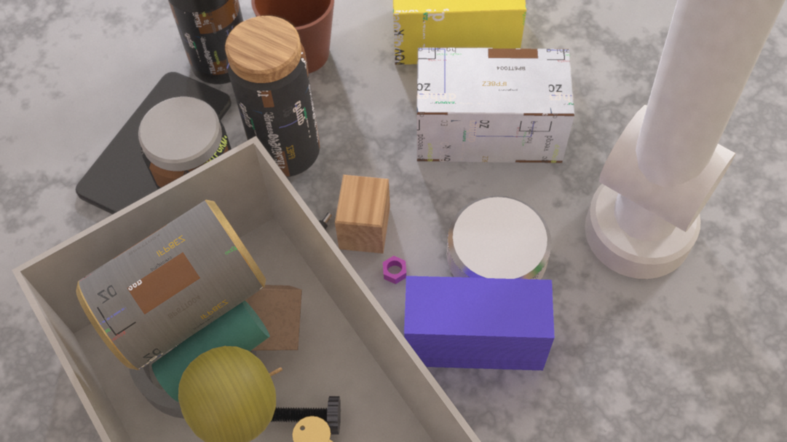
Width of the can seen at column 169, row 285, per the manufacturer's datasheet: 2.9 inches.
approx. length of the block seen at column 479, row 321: 4.5 inches
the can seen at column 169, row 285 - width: 2.9 inches
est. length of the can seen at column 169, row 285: 4.4 inches
